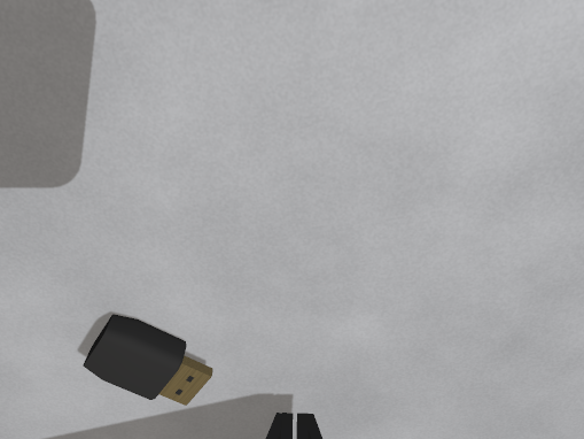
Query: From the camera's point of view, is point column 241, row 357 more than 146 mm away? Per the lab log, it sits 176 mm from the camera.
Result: yes
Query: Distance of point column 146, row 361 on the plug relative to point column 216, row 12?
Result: around 105 mm
